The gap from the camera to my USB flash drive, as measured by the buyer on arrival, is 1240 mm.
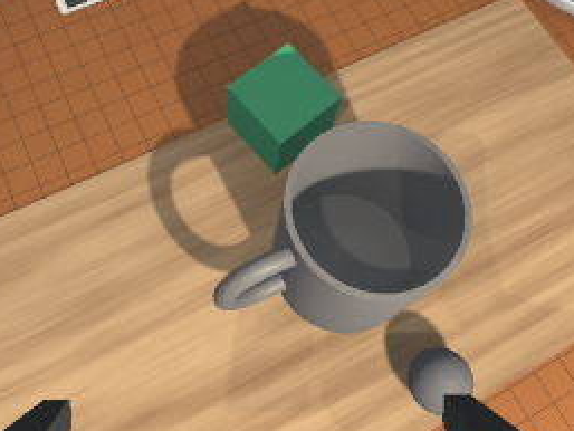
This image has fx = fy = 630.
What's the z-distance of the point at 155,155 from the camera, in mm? 366 mm.
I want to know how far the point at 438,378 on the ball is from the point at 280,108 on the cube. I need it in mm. 154 mm.
